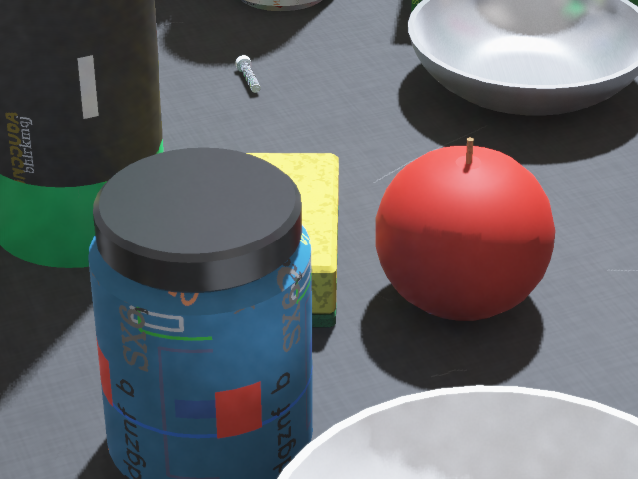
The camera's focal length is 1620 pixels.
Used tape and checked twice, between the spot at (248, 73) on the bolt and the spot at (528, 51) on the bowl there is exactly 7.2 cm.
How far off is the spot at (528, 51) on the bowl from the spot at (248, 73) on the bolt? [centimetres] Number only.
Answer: 7.2
